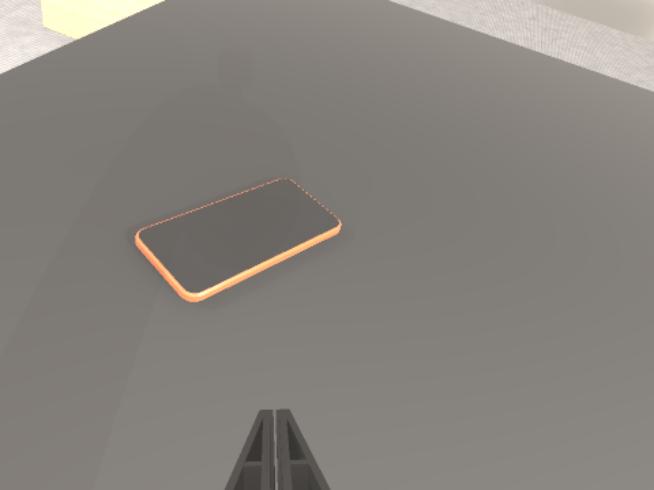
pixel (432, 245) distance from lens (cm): 46.9
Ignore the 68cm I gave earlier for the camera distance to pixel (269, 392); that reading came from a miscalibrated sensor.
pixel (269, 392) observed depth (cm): 31.8
